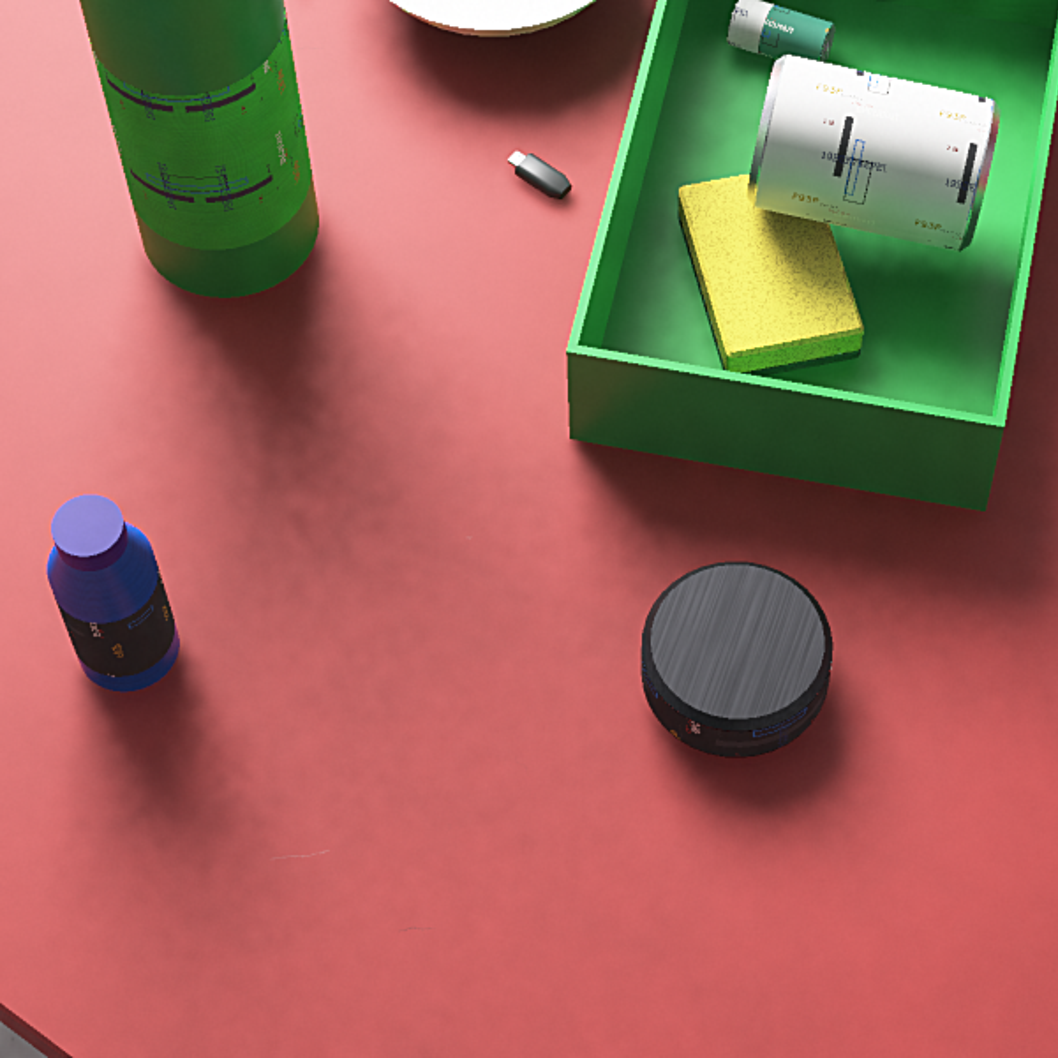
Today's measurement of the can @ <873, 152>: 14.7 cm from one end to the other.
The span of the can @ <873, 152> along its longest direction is 14.7 cm.
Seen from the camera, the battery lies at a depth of 189.5 cm.
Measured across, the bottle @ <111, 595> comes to 5.9 cm.
